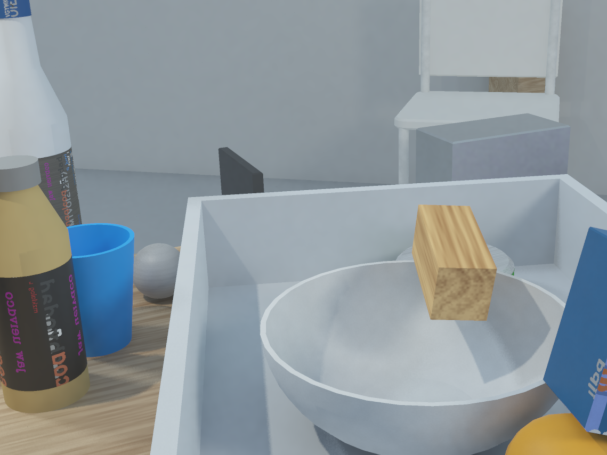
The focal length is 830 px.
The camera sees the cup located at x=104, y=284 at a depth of 54 cm.
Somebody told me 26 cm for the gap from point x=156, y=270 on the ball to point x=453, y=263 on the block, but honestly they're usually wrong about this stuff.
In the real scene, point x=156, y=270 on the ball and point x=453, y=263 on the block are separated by 25 cm, point to point.
